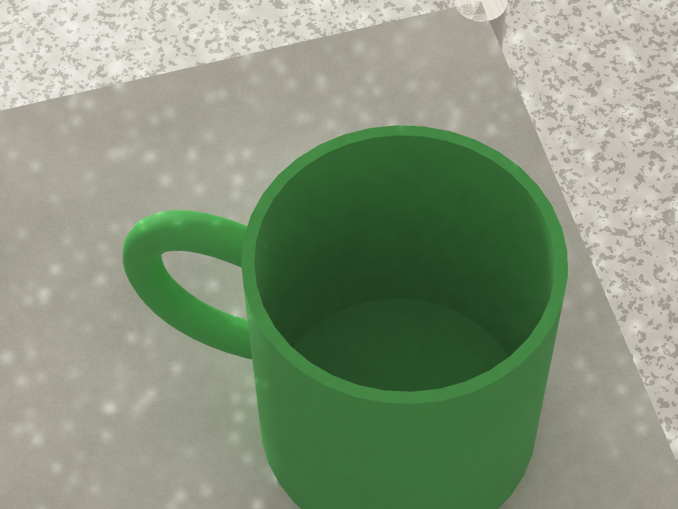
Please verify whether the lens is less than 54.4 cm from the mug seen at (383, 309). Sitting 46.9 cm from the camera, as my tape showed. yes
